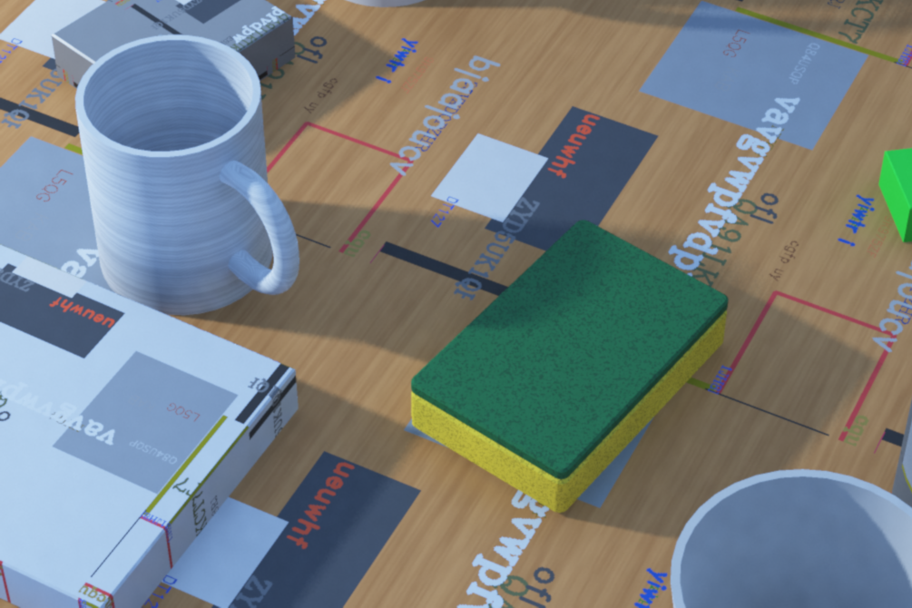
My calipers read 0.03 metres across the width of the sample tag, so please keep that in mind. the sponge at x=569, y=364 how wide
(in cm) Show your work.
Distance from the camera: about 89.9 cm
Edge pixels: (499, 295), (642, 428)
Apparent size = sqrt((642 - 499)^2 + (428 - 295)^2) = 195 px
Focal length: about 2300 px
Actual size = distance from the camera * apparent size / focal length = 89.9 * 195 / 2300 = 7.6 cm
